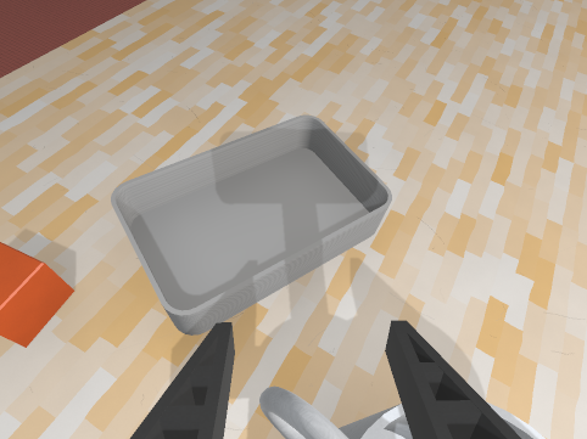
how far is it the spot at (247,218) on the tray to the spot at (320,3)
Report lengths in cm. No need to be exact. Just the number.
37
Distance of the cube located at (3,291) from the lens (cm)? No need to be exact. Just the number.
19
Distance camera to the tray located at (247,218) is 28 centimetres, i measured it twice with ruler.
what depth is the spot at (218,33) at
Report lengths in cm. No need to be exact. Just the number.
43
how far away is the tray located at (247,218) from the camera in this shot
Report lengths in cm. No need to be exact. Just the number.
28
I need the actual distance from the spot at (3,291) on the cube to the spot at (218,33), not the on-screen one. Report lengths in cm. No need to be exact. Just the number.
36
